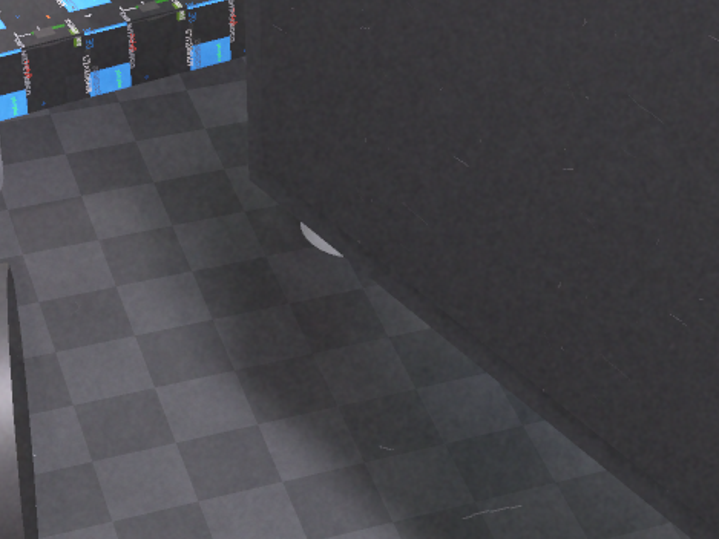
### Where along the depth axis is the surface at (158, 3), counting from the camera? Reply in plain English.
Estimated at 96.8 centimetres.

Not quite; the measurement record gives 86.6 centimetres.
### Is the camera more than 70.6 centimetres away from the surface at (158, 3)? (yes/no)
yes

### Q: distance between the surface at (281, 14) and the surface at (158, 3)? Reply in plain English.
It comes to 30.5 centimetres.

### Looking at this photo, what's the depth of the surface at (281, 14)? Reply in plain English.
The camera is 57 centimetres from the surface at (281, 14).

